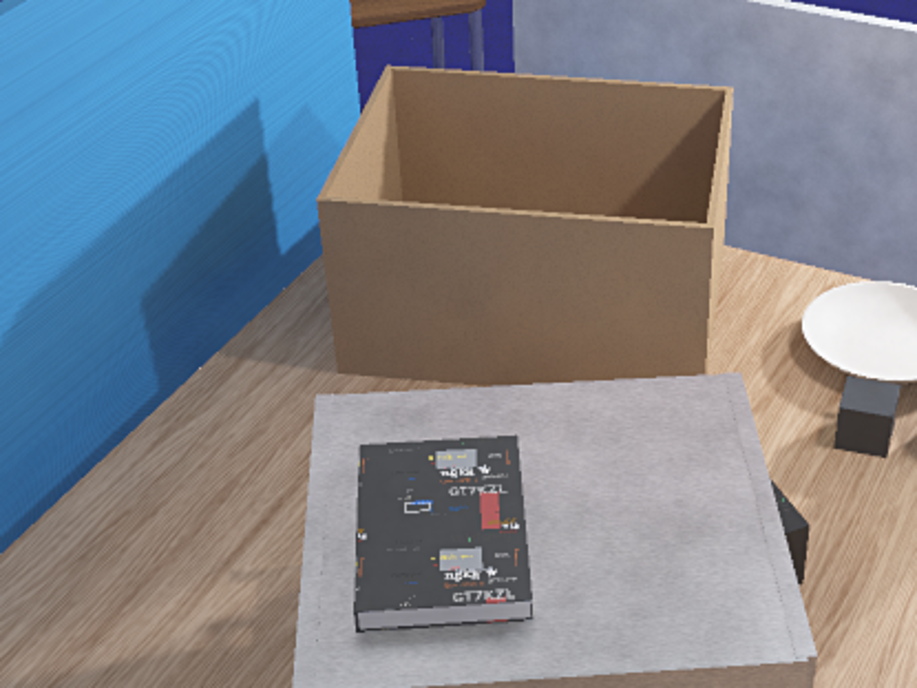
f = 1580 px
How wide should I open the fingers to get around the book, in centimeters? I'd estimate 11.7 centimetres.
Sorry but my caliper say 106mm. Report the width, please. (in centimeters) 10.6 centimetres
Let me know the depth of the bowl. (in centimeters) The camera is 161.7 centimetres from the bowl.
